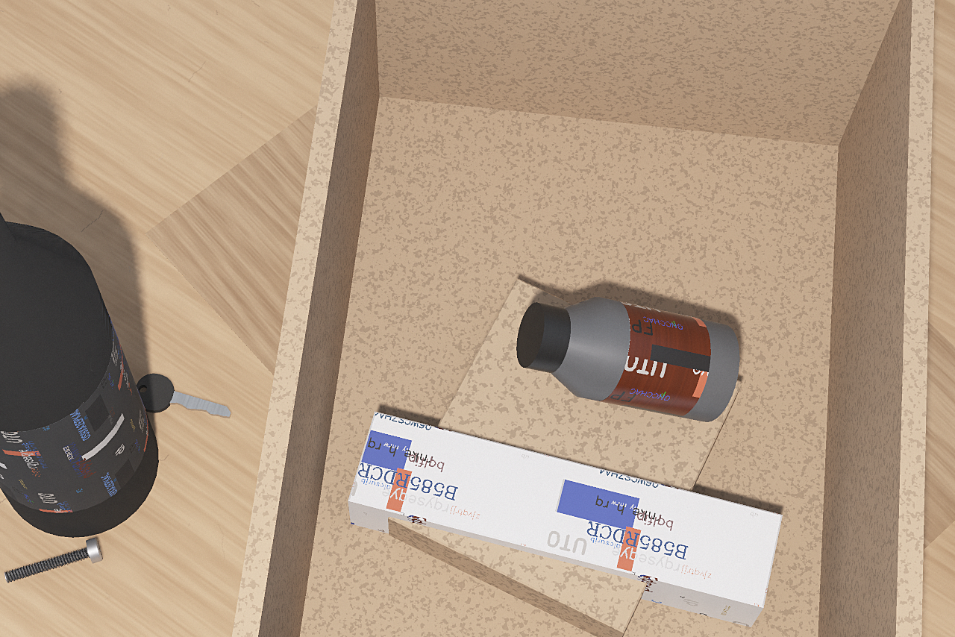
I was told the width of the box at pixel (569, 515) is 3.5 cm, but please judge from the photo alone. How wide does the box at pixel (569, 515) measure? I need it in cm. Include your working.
Depth ≈ 88.8 cm
Opposite edges: (554, 558), (579, 463)
Apparent size = √((579 − 554)² + (558 − 463)²) = 98 px
Focal length ≈ 1940 px
Real size = depth × apparent size / focal length = 88.8 × 98 / 1940 = 4.5 cm
